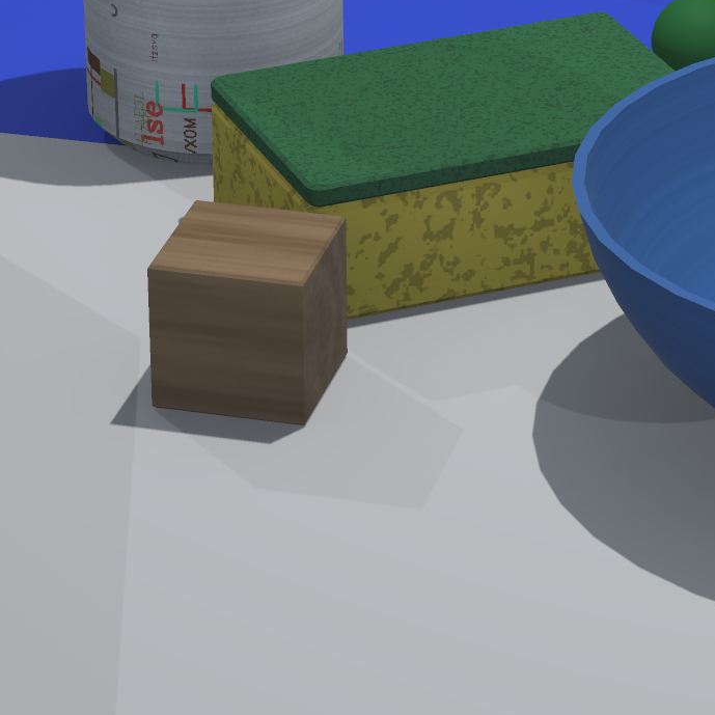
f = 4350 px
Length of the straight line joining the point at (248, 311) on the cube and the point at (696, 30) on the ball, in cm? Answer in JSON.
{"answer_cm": 22.4}
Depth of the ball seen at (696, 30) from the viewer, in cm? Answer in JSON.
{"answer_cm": 120.2}
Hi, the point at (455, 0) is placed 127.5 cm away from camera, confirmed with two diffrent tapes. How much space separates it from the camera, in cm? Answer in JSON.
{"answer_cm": 127.5}
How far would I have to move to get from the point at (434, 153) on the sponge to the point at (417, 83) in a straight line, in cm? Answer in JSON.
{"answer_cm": 4.3}
